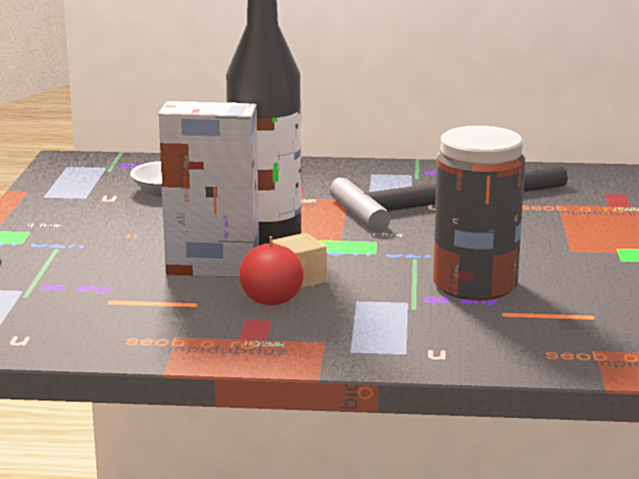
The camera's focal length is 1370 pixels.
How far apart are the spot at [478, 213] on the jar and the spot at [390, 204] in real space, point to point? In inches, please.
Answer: 10.3 inches
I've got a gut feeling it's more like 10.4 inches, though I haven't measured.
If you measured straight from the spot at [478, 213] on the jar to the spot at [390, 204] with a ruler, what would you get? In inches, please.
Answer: 10.3 inches
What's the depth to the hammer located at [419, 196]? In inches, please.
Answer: 61 inches
